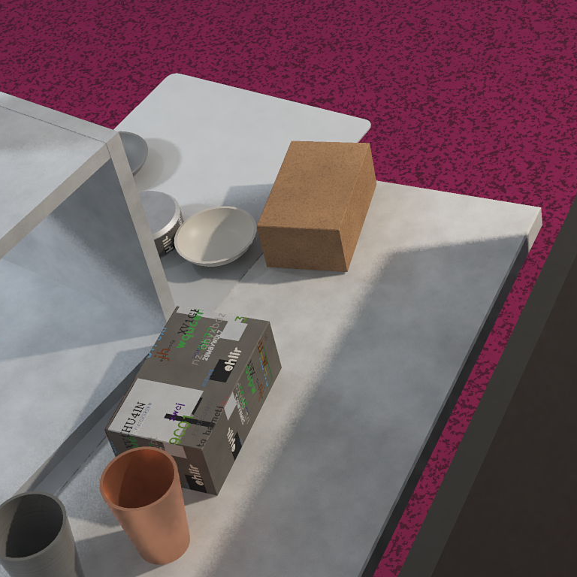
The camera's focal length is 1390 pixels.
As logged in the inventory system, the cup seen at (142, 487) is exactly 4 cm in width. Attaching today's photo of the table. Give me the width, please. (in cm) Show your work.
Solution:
Real size = 4.0 cm (your figure)
Answer: 4.0 cm
